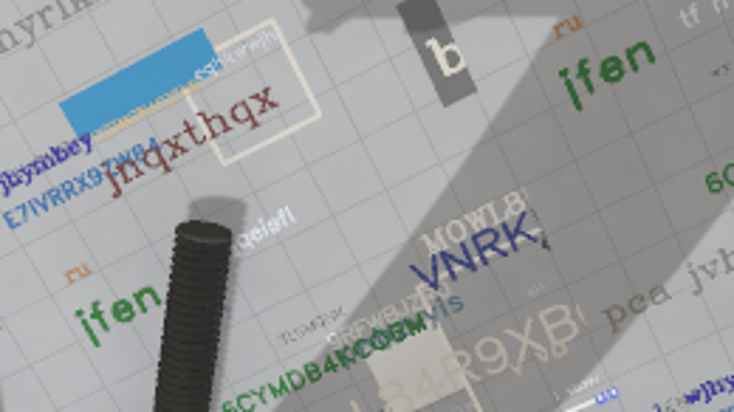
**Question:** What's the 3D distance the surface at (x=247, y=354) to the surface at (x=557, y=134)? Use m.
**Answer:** About 0.131 m

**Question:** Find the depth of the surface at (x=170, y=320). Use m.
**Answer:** About 0.292 m

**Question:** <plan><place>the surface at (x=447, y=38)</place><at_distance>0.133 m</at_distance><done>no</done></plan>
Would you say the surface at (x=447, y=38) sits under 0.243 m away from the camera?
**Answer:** No

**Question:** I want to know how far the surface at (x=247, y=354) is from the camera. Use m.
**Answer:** About 0.321 m

